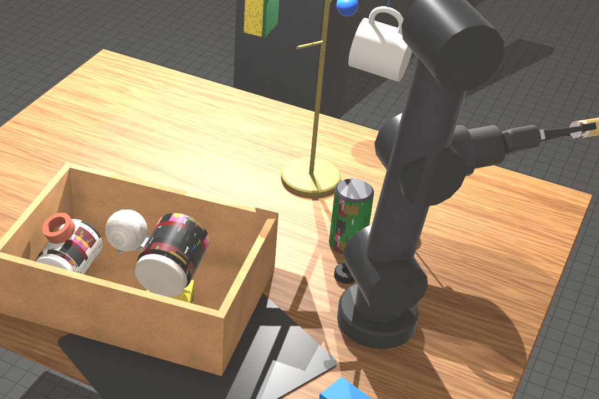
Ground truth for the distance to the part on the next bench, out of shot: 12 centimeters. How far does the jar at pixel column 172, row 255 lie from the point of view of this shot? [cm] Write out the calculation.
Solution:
Real size ~ 12.9 cm
Edge pixels: (152, 292), (191, 216)
Size in the image = sqrt((191 - 152)**2 + (292 - 216)**2) = 85 px
Focal length ~ 1000 px
Depth = focal length * real size / size in the image = 1000 * 12.9 / 85 = 151.8 cm
